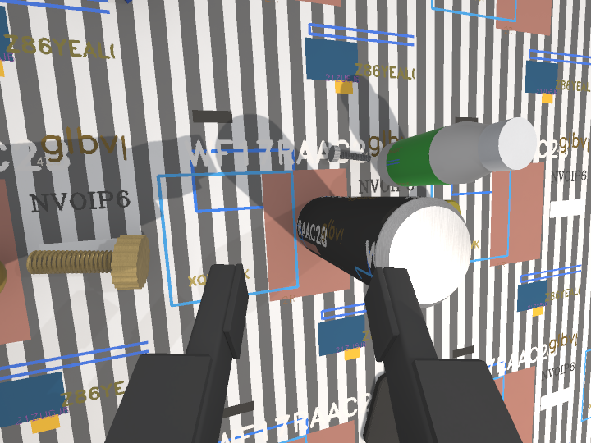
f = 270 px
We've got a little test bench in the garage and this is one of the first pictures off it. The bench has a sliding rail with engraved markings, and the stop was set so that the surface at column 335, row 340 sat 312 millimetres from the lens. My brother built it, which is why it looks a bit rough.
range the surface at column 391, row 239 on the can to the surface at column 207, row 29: 248 millimetres
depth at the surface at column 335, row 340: 312 millimetres
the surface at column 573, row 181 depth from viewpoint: 394 millimetres
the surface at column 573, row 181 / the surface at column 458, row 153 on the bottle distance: 332 millimetres
